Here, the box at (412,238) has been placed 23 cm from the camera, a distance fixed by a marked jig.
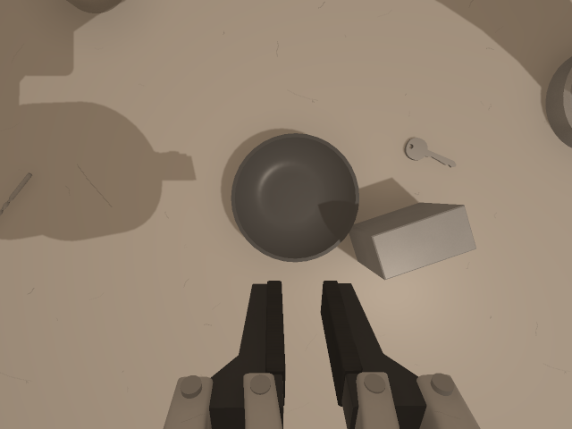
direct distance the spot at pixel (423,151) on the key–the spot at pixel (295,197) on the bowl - 12 cm
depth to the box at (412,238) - 23 cm
